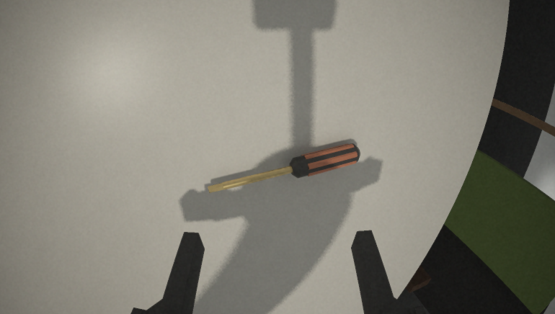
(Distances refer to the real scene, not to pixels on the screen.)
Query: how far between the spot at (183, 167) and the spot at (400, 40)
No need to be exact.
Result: ~18 cm
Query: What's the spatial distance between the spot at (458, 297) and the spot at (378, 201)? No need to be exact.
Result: About 221 cm, straight-line.
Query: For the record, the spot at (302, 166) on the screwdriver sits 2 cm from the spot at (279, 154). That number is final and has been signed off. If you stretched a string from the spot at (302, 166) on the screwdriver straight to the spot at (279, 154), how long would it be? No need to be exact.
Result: Using the given value, 2 cm.
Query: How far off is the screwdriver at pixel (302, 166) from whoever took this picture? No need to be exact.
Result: Depth: 19 cm.
